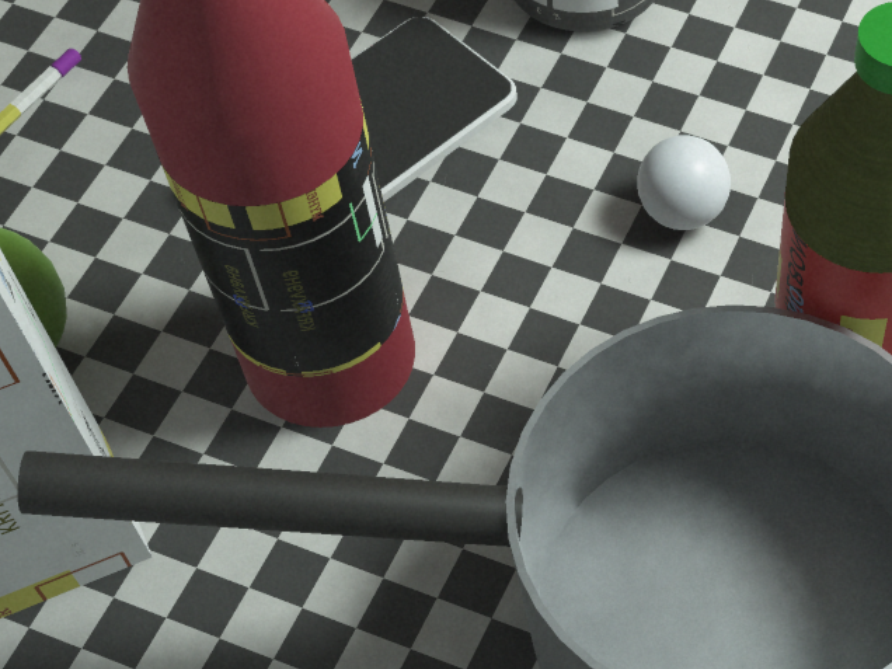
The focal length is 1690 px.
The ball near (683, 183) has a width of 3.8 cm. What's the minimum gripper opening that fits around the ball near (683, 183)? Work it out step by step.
Actual span ≈ 3.8 cm (from the question)
No estimate is needed, so the answer is 3.8 cm.
